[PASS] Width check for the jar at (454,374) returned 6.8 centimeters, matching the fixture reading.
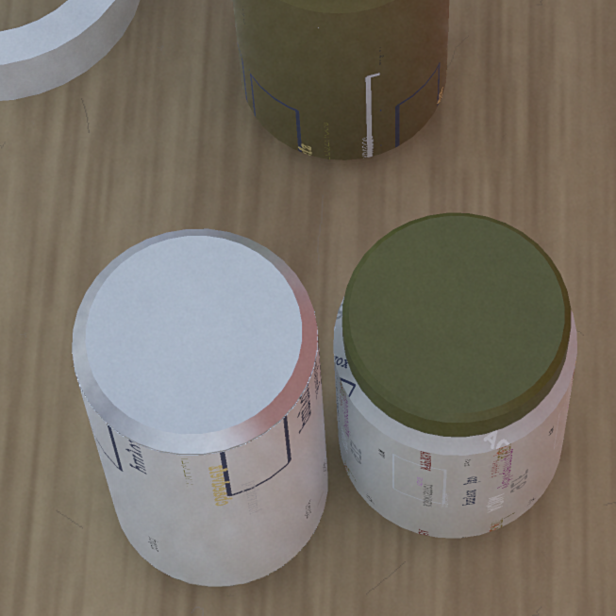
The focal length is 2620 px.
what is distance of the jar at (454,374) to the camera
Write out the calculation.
True size = 6.8 cm, as given
Endpoints: (335, 375), (573, 375)
Size in pixels = 573 − 335 = 238 px
Depth = focal length × true size ÷ size in pixels = 2620 × 6.8 ÷ 238 = 74.9 cm
